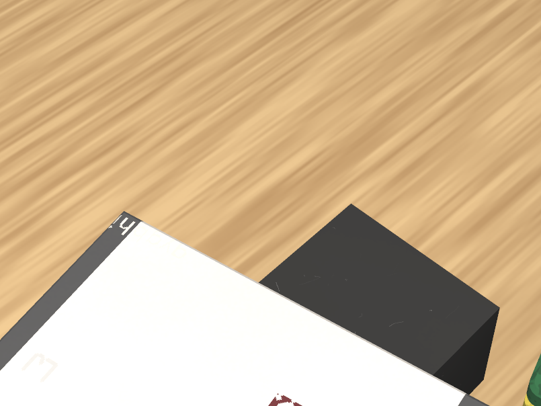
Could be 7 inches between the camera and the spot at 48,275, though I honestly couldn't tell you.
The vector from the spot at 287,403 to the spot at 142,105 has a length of 7 inches.
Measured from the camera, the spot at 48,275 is 12 inches away.
